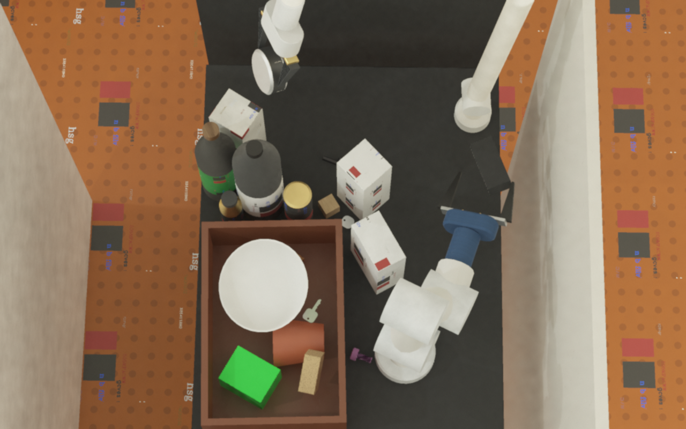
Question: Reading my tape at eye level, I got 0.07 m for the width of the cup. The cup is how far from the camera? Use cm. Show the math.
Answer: Actual size = 7.0 cm (as stated)
Edges: (273, 343), (323, 343)
Apparent size = 323 - 273 = 50 px
Focal length ~ 1690 px
Distance = focal length * actual size / apparent size = 1690 * 7.0 / 50 = 236.6 cm
